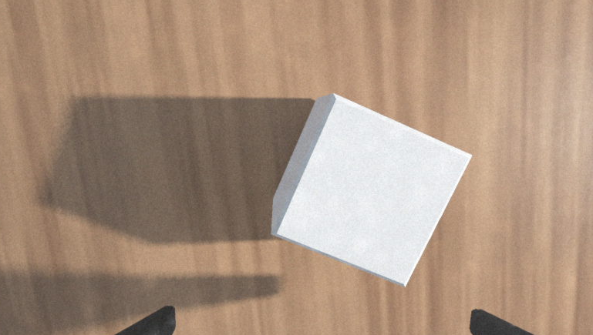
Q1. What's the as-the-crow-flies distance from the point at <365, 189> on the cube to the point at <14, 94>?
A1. They're about 11.9cm apart.

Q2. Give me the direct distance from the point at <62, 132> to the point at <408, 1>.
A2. About 12.6cm, straight-line.

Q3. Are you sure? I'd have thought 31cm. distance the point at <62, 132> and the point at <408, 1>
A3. I get 12.6cm.

